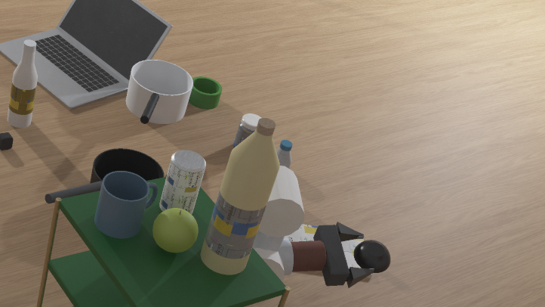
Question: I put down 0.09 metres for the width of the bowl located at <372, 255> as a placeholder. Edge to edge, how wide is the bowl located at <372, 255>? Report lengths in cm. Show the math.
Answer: Distance ≈ 234.4 cm
Endpoints: (355, 249), (390, 262)
Apparent size = √((390 − 355)² + (262 − 249)²) = 37 px
Focal length ≈ 1050 px
Physical size = distance × apparent size / focal length = 234.4 × 37 / 1050 = 8.3 cm
